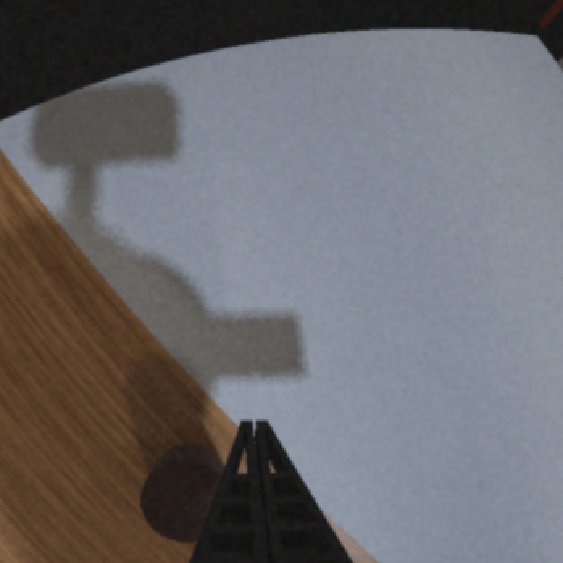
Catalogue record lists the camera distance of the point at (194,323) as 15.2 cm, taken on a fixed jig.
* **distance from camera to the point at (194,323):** 15.2 cm
